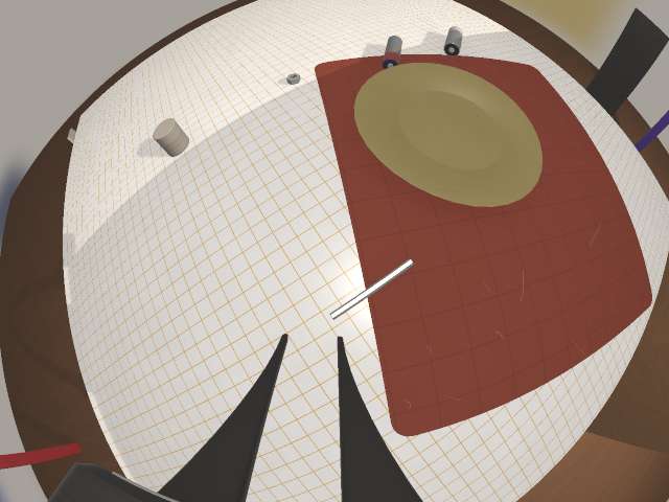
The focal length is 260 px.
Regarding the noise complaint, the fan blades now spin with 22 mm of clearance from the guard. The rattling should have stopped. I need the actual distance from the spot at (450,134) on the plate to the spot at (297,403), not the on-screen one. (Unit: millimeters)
Around 241 mm

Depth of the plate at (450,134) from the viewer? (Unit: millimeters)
Around 196 mm

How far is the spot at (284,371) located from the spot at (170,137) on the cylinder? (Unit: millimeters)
Around 230 mm

